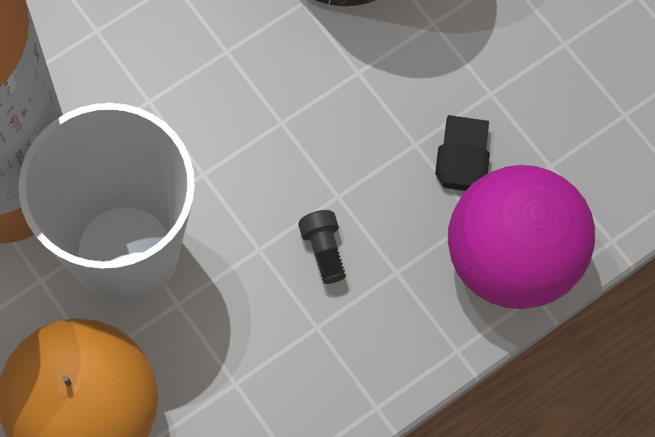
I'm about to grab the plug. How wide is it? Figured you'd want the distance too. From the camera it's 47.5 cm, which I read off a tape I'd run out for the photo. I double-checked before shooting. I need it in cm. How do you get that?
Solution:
Depth = 47.5 cm (given)
Edges: (437, 150), (489, 157)
Size in pixels = sqrt((489 - 437)^2 + (157 - 150)^2) = 52 px
Focal length: about 1220 px
True size = depth * size in pixels / focal length = 47.5 * 52 / 1220 = 2.0 cm
